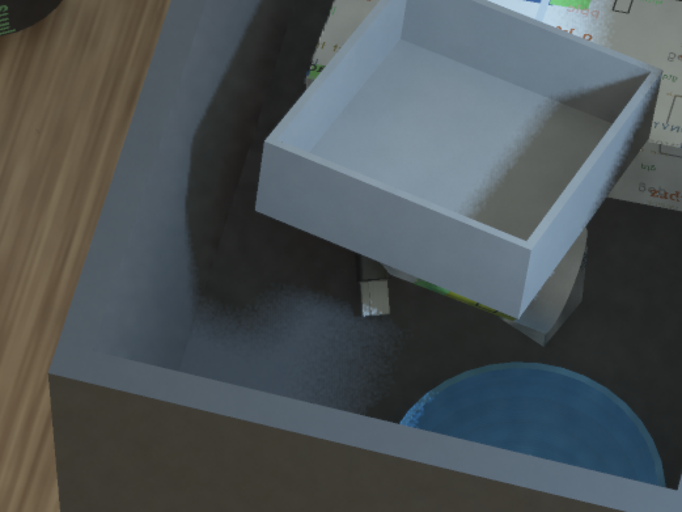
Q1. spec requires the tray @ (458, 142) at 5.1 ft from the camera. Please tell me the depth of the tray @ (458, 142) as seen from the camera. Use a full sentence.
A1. Seen from the camera, the tray @ (458, 142) lies at a depth of 6.9 ft.

